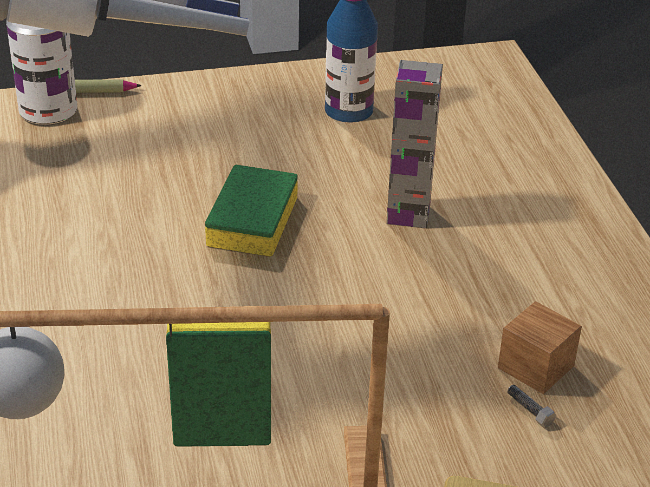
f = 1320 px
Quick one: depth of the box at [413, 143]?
approximately 1.29 m
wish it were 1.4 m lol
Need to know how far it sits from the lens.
approximately 1.29 m
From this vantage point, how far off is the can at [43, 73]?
approximately 1.441 m
